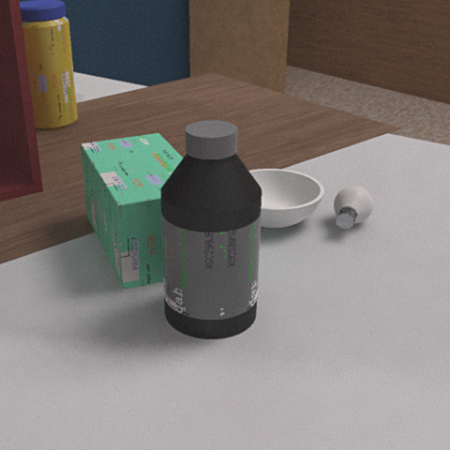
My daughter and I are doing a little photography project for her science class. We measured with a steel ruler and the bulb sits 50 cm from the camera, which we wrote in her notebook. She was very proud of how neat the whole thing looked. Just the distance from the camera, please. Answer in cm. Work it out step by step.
Distance ≈ 50.0 cm (from the question)
So the depth is 50.0 cm.
